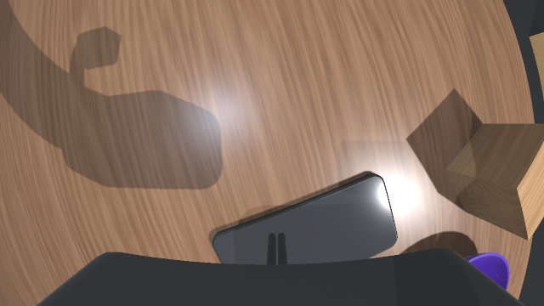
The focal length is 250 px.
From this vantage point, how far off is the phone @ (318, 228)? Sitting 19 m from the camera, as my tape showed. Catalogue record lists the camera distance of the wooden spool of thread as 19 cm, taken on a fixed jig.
About 18.7 cm, going by the photo. Is 19 m a typo?
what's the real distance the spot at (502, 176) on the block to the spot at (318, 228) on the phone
Roughly 15 cm.
